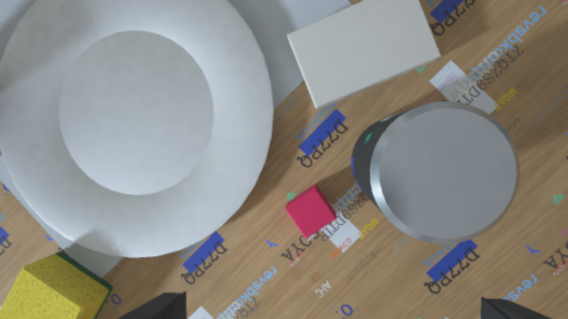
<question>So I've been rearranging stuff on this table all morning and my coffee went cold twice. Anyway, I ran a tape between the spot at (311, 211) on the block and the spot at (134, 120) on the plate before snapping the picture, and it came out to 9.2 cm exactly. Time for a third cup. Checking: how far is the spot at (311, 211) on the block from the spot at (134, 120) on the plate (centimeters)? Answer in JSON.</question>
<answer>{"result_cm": 9.2}</answer>
